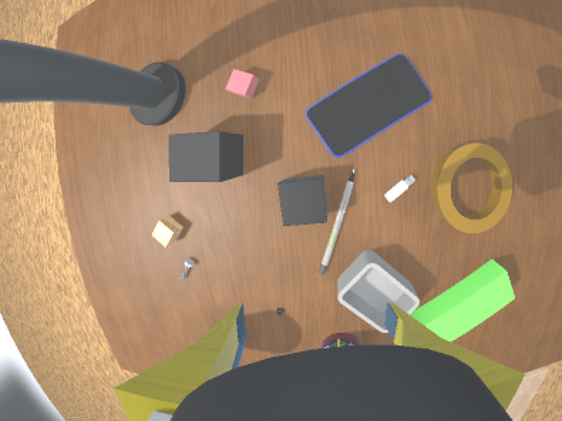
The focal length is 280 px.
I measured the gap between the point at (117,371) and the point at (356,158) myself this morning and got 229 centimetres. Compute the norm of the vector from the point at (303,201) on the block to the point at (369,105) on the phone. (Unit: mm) 126 millimetres
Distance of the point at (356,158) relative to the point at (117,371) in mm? 2290 millimetres
